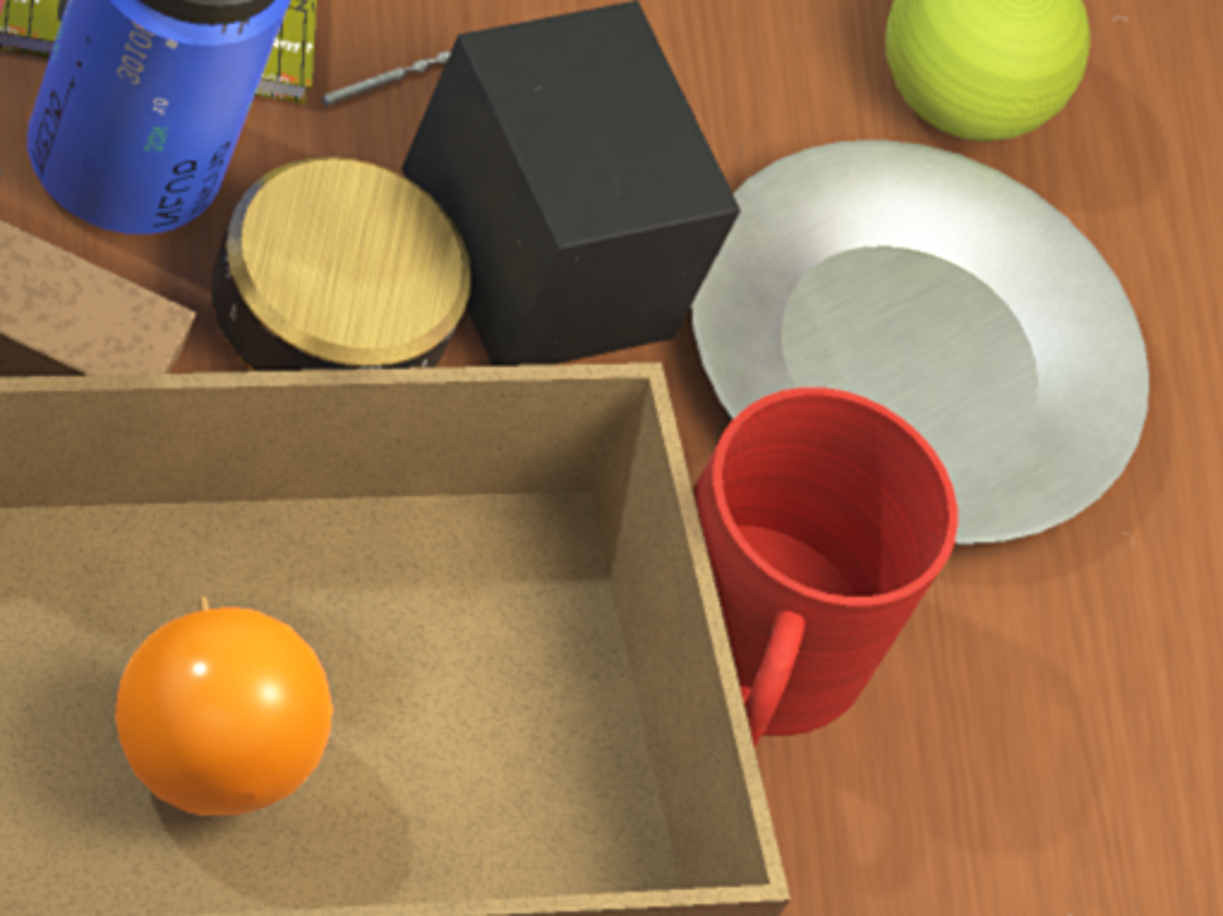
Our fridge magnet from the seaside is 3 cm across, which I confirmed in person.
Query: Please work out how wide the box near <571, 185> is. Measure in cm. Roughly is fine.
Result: 9 cm
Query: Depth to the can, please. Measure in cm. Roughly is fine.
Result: 180 cm
